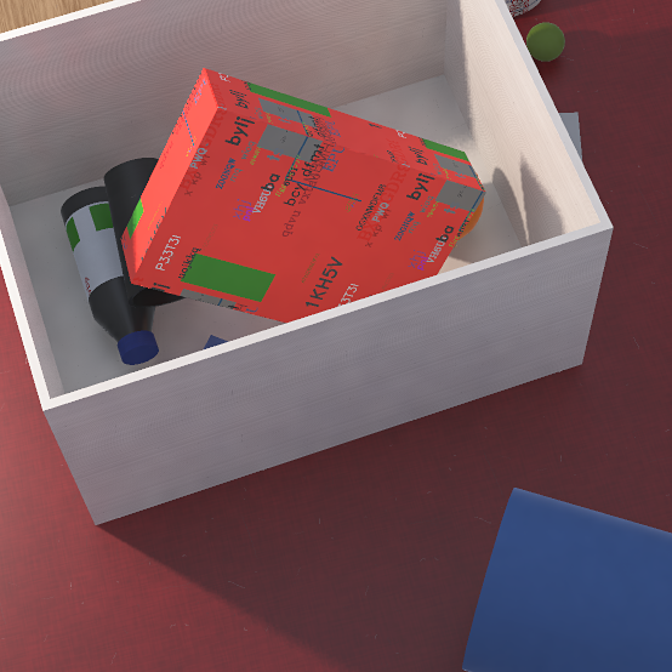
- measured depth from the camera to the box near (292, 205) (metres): 1.24
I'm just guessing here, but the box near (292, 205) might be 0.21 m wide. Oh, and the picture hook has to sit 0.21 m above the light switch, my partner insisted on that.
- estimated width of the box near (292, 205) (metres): 0.23
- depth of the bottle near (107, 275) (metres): 1.35
